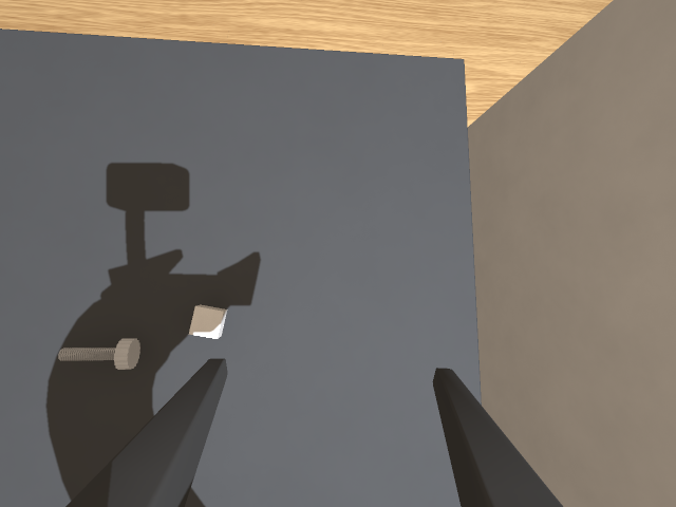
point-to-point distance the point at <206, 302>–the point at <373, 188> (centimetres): 22
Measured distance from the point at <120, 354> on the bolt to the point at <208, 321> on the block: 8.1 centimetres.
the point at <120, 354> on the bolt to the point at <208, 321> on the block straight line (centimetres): 8.1
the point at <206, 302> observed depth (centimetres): 36.6
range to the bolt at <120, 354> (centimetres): 32.5
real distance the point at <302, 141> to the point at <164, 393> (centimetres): 30.2
